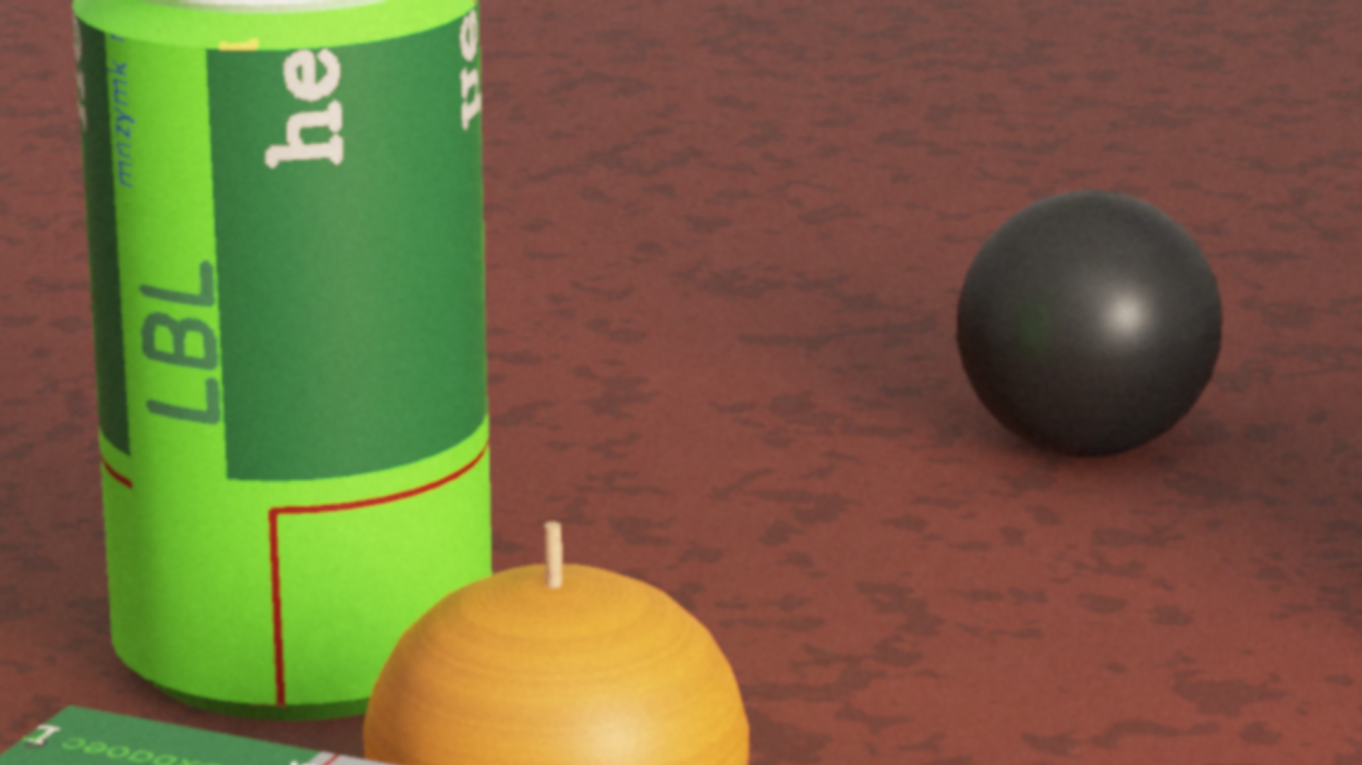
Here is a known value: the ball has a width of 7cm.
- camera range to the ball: 103cm
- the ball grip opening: 7cm
